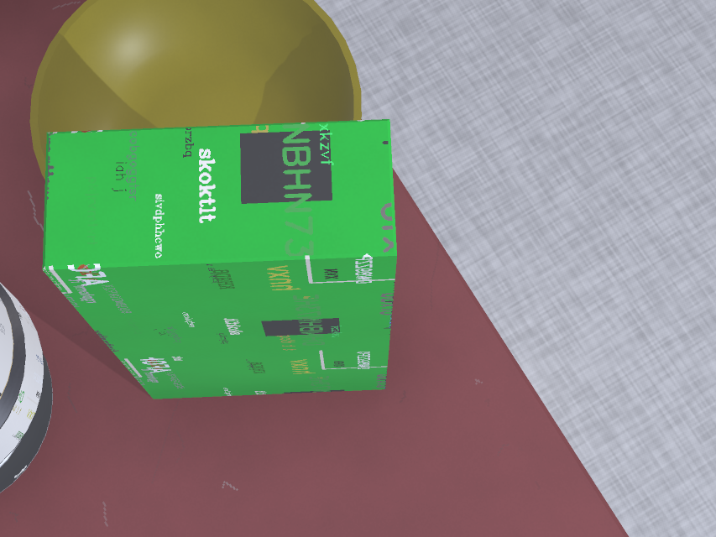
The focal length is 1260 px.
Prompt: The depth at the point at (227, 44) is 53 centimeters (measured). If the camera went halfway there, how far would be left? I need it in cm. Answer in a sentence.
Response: It works out to 26.5 centimeters.

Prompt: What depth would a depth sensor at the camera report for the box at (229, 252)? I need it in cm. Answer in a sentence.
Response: Measured from the camera, the box at (229, 252) is 32.4 centimeters away.

